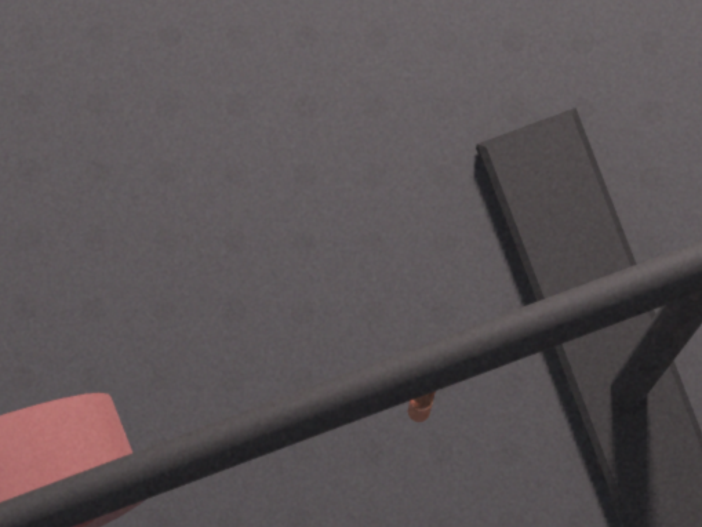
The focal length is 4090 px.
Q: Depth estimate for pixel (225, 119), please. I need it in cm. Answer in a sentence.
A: I'd say 116.6 centimetres.
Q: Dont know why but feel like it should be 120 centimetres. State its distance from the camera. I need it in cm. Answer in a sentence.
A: It's about 116.6 centimetres away.
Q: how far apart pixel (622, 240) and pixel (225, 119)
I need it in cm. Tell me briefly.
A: Estimated: 11.9 centimetres.
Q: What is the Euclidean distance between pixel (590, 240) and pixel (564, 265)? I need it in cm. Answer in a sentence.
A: My estimate is 1 centimetre.
